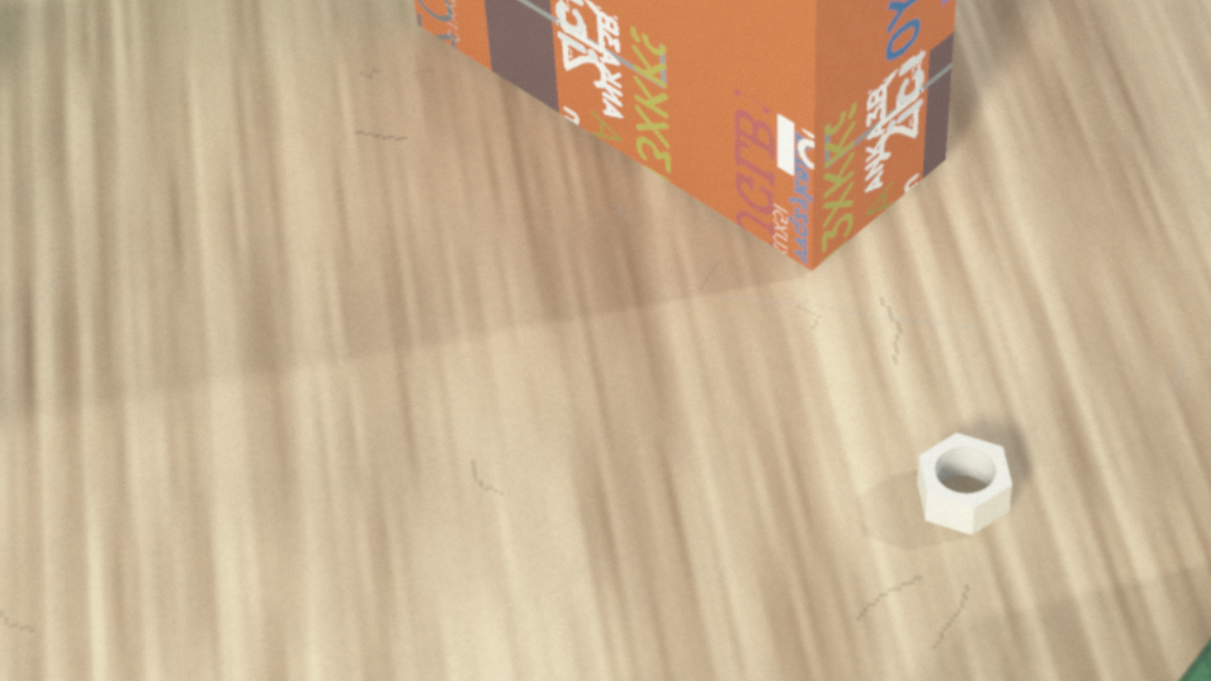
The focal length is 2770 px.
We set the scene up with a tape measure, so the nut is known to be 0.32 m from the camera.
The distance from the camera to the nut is 0.32 m.
